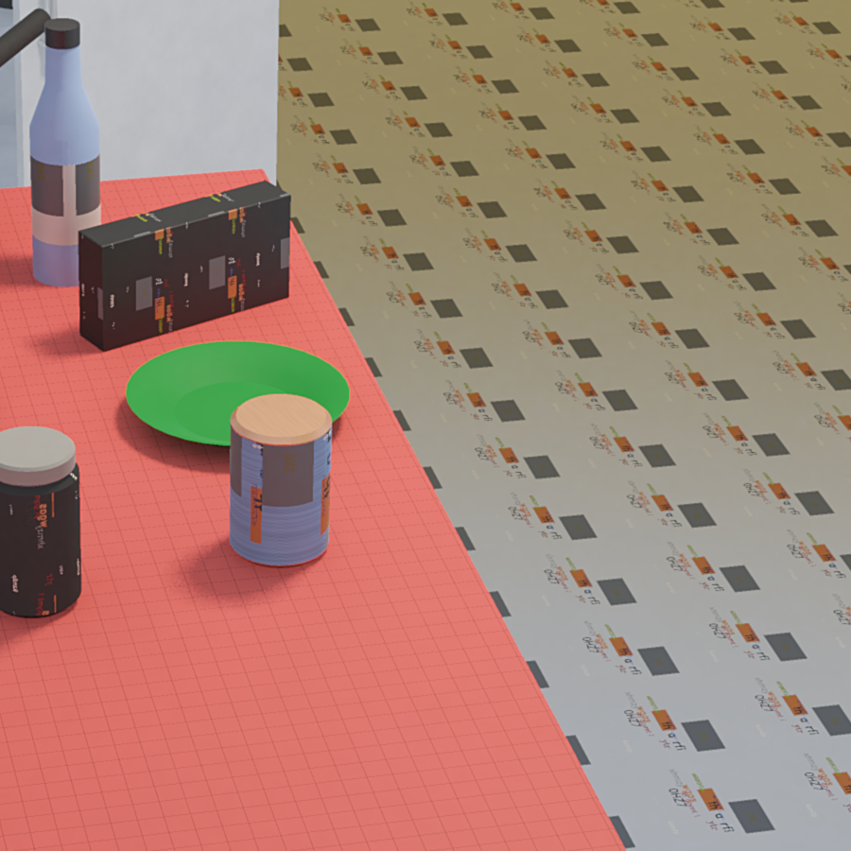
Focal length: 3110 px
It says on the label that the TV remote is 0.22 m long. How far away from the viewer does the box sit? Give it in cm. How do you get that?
True size ~ 10.5 cm
Edge pixels: (169, 206), (200, 322)
Size in the image = sqrt((200 - 169)**2 + (322 - 206)**2) = 120 px
Distance from the camera = focal length * true size / size in the image = 3110 * 10.5 / 120 = 272.1 cm
